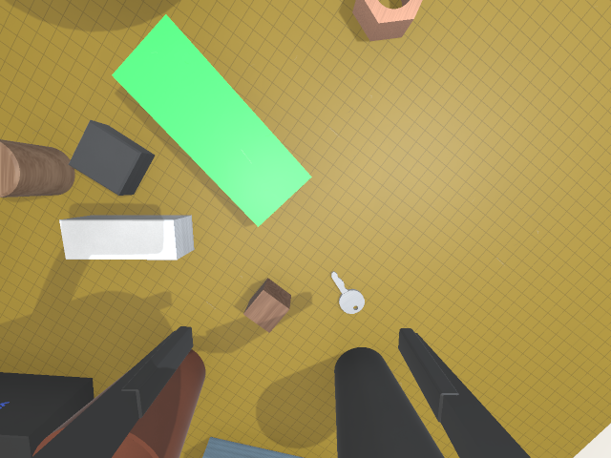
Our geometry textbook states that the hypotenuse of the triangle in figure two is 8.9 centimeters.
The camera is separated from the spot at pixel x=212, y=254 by 20.4 centimeters.
